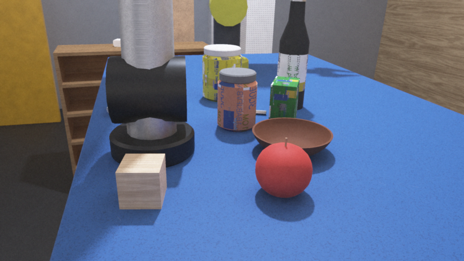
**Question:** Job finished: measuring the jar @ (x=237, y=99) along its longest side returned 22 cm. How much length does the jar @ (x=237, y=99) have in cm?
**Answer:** 22 cm

